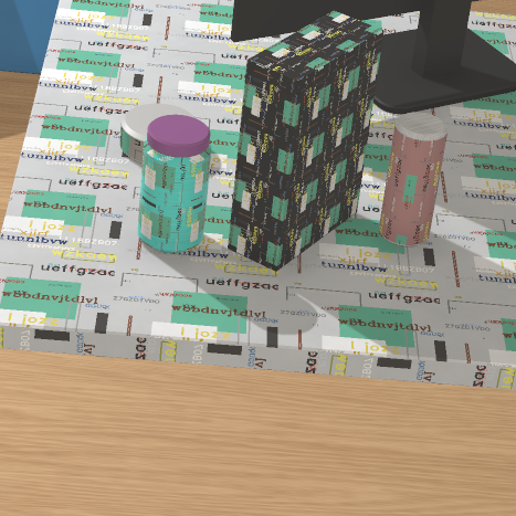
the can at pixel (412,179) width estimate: 0.05 m
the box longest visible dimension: 0.25 m
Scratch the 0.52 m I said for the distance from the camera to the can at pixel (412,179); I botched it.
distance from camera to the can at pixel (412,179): 1.77 m
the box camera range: 1.69 m
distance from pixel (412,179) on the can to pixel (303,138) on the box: 0.14 m
